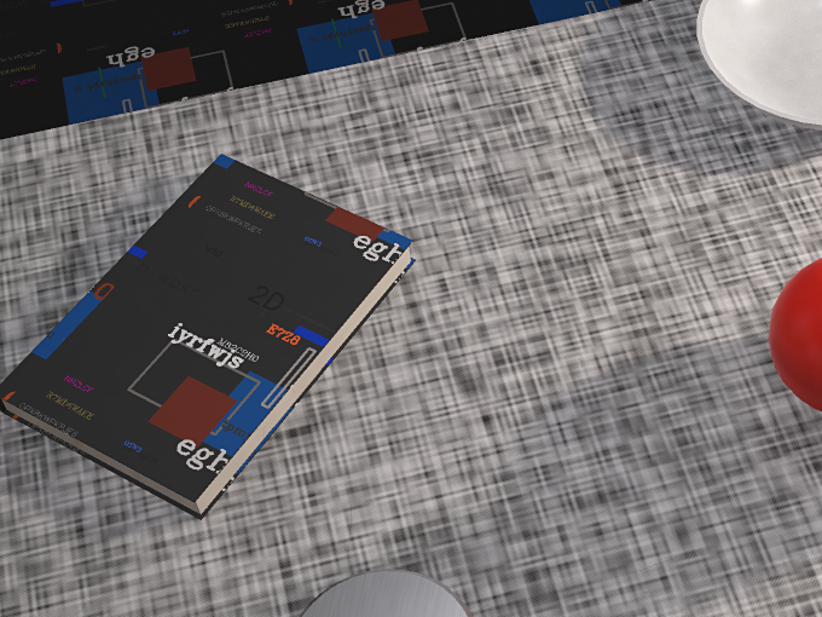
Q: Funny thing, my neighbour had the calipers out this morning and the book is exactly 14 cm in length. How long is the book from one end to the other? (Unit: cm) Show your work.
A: Physical size = 14.0 cm (from the question)
No estimate is needed, so the answer is 14.0 cm.
